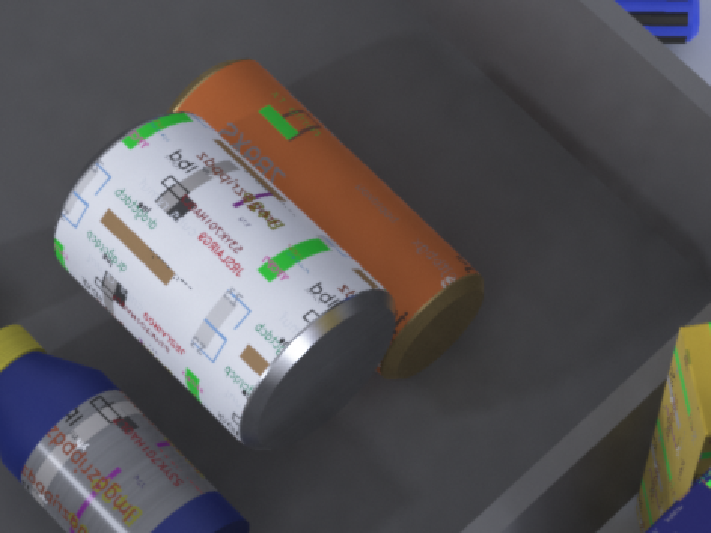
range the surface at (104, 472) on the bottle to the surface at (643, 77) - 23.8 cm
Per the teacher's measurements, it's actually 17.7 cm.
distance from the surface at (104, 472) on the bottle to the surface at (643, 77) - 17.7 cm
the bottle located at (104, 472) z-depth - 64.5 cm
